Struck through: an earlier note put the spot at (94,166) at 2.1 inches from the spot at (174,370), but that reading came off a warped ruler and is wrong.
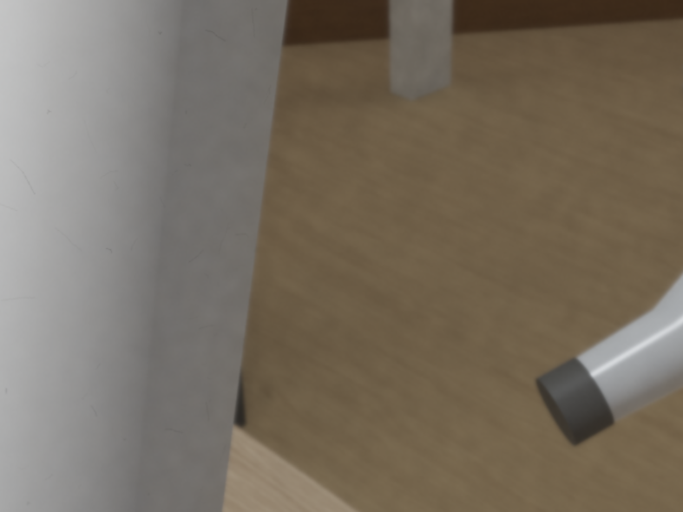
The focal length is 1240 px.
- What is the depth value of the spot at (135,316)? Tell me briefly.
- Approximately 10.2 inches.
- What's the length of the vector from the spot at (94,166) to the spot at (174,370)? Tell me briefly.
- About 2 inches.
